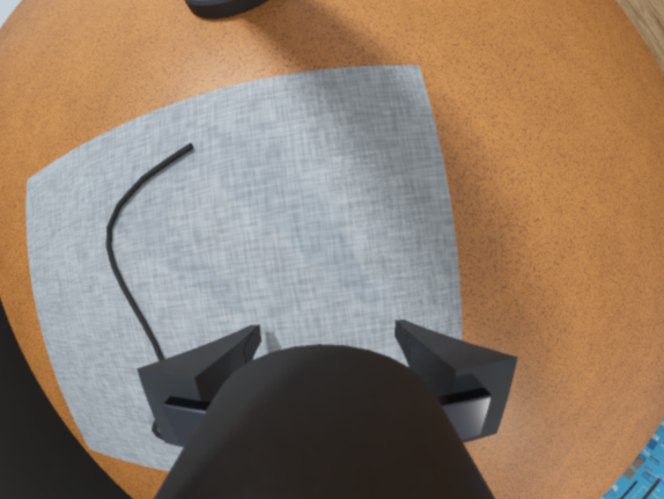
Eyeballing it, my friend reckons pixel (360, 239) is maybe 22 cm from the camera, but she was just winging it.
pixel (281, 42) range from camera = 16 cm.
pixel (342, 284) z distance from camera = 16.5 cm.
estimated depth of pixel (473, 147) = 16.5 cm.
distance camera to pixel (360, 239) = 16.5 cm.
